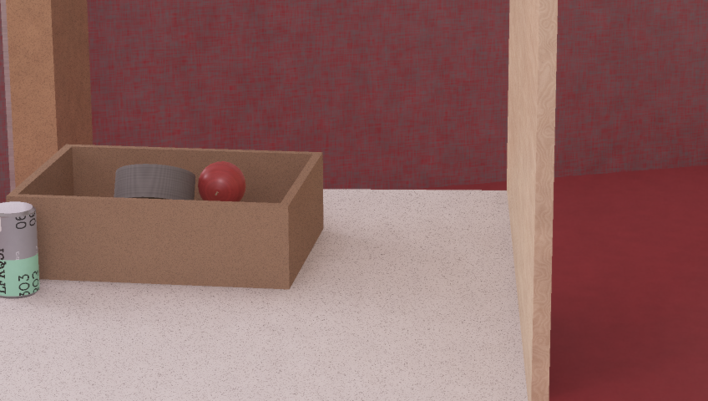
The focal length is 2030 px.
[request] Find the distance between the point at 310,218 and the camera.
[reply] 297 cm
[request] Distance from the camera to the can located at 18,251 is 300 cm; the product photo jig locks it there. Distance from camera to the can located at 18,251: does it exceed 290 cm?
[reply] yes
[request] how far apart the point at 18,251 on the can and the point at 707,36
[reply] 425 cm
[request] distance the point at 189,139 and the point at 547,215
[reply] 407 cm
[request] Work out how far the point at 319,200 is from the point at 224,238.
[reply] 30 cm
